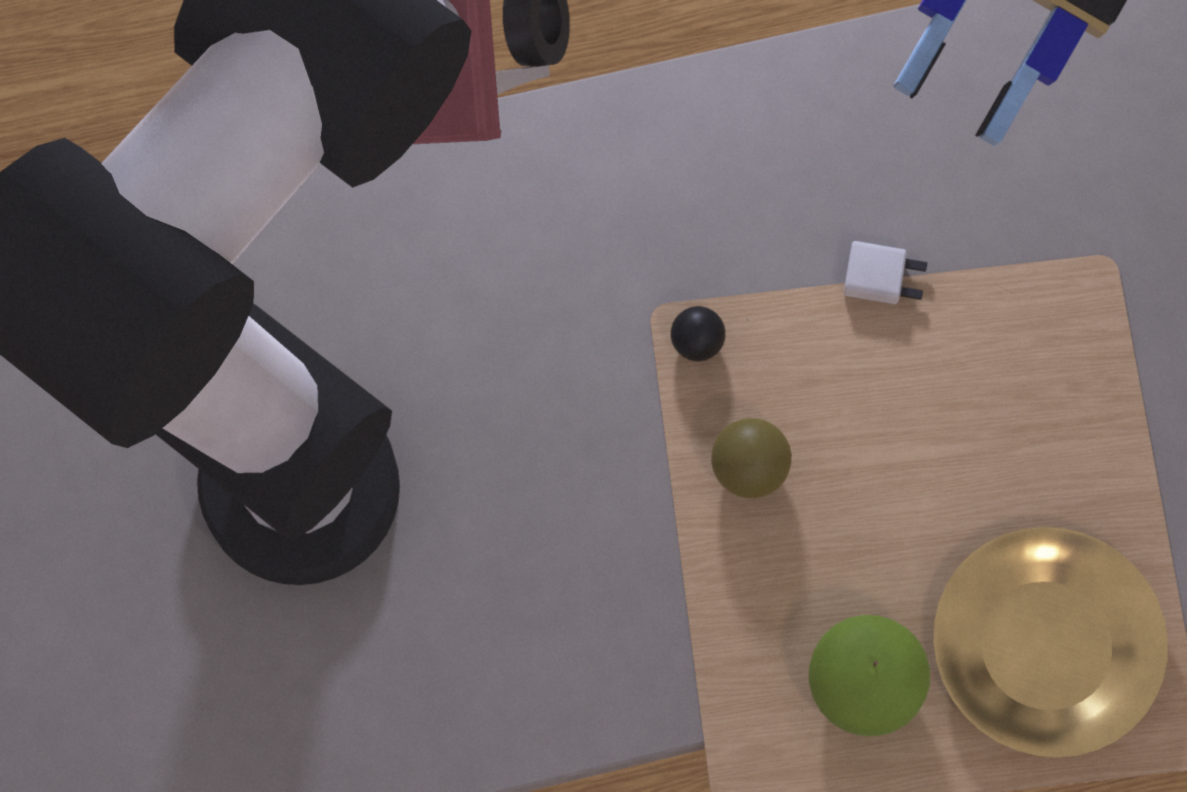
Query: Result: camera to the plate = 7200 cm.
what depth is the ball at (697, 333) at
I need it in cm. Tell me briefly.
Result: Depth: 184 cm.
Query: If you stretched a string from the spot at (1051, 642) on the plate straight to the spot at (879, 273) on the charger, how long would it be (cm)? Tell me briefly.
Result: Roughly 29 cm.
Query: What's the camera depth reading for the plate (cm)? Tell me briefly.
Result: Roughly 181 cm. The 7200 cm figure must have the wrong number or unit.
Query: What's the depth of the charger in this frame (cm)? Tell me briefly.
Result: Close to 187 cm.
